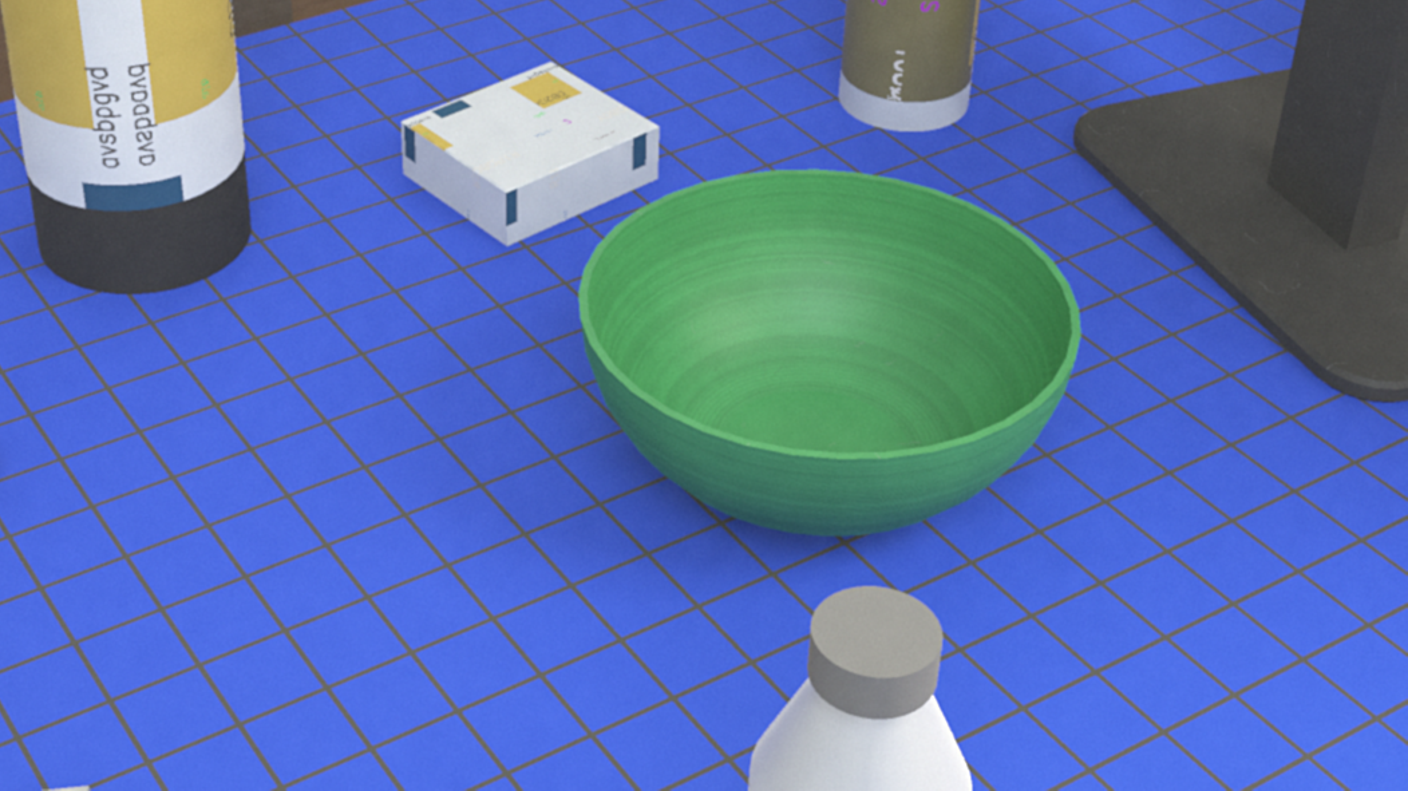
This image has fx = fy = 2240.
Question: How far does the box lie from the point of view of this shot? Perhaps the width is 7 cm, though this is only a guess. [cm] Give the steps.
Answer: True size ≈ 9.4 cm
Edge pixels: (431, 192), (634, 111)
Size in pixels = √((634 - 431)² + (192 - 111)²) = 219 px
Distance from the camera = focal length · true size / size in pixels = 2240 · 9.4 / 219 = 96.1 cm
